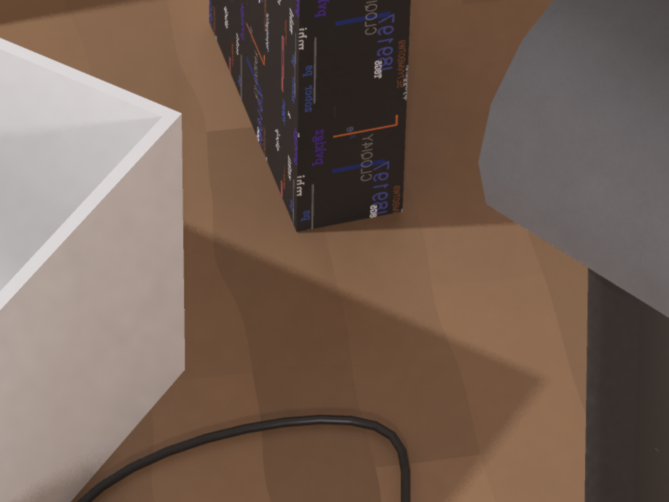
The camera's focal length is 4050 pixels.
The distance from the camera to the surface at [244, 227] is 206 centimetres.
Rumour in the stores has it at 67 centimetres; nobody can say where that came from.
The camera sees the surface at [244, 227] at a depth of 206 centimetres.
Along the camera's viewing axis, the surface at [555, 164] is 112 centimetres out.
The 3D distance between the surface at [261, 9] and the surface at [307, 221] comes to 11 centimetres.
